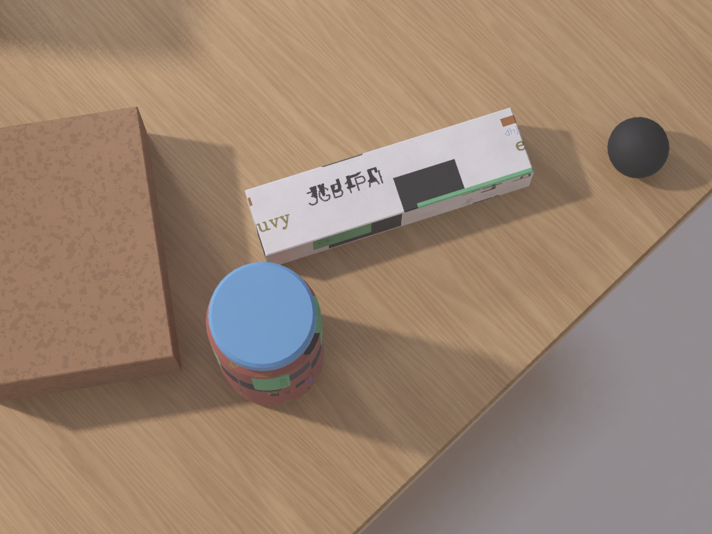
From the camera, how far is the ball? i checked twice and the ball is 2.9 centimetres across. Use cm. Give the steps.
True span = 2.9 cm (as stated)
Edge pixels: (609, 157), (667, 138)
Span in the image = sqrt((667 - 609)^2 + (157 - 138)^2) = 61 px
Focal length ≈ 1960 px
Depth = focal length * true span / span in the image = 1960 * 2.9 / 61 = 93.2 cm
